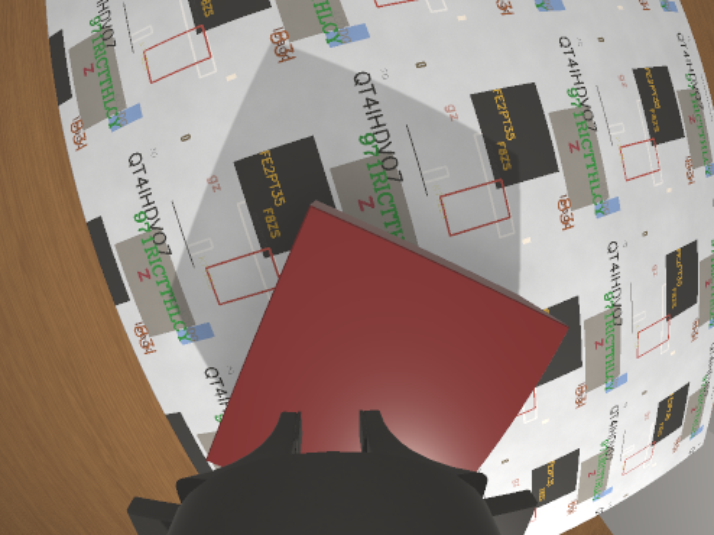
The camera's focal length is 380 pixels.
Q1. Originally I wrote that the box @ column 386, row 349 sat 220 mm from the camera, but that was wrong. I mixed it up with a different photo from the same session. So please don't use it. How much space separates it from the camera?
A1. 192 mm

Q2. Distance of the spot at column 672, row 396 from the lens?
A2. 308 mm

